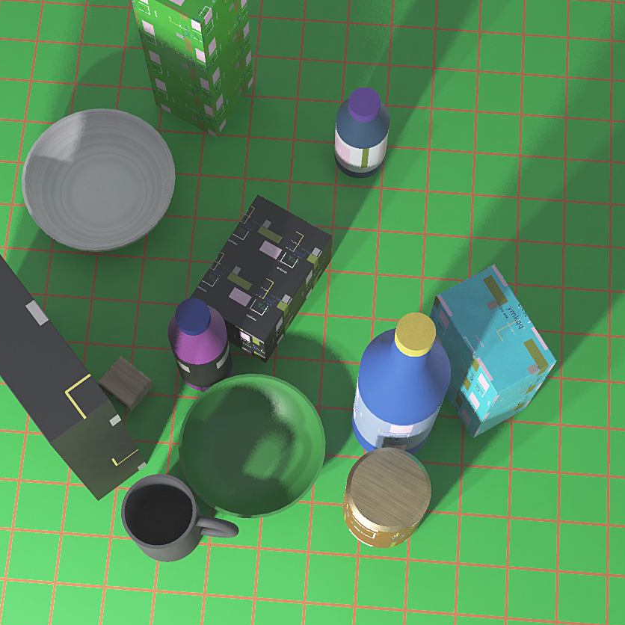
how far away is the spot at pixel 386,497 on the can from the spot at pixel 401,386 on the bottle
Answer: 5.2 inches
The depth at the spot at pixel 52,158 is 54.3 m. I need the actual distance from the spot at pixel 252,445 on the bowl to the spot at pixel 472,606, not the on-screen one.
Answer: 10 inches
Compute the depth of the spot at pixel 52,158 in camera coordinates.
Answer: Roughly 54.3 inches. The 54.3 m figure must have the wrong number or unit.
